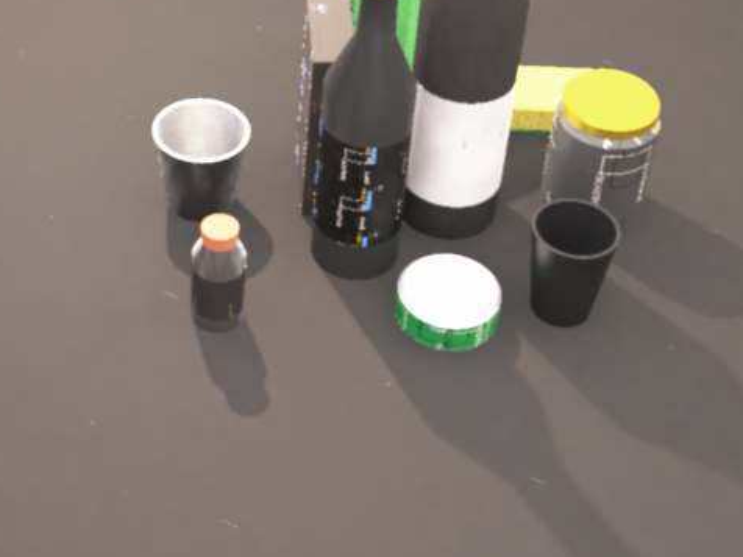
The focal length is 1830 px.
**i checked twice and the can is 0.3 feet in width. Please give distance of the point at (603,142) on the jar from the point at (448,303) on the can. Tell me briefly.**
Straight line: 0.7 feet.

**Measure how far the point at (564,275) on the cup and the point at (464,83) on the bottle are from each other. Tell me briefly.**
0.6 feet

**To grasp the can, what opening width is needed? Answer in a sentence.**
You said it's 0.3 feet.

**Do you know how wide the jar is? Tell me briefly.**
0.3 feet

